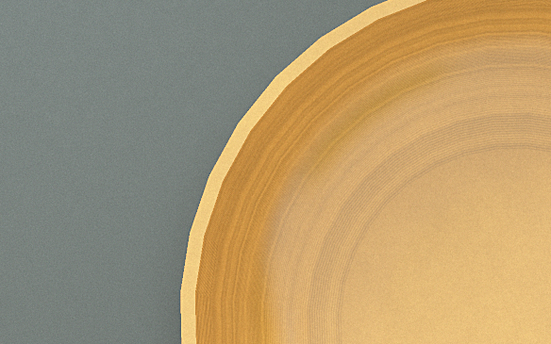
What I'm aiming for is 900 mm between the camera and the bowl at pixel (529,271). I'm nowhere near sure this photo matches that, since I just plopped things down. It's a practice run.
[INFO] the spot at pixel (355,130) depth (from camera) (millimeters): 460
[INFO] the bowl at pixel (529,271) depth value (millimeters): 464
